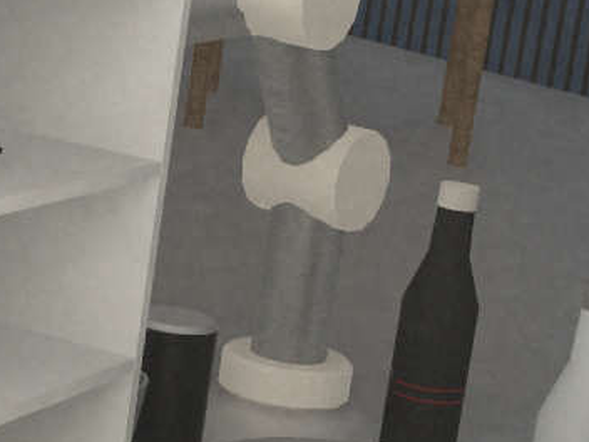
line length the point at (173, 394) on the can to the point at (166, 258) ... 0.8 m
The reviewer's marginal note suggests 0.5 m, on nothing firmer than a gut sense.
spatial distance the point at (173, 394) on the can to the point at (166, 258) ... 0.8 m
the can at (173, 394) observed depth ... 1.7 m
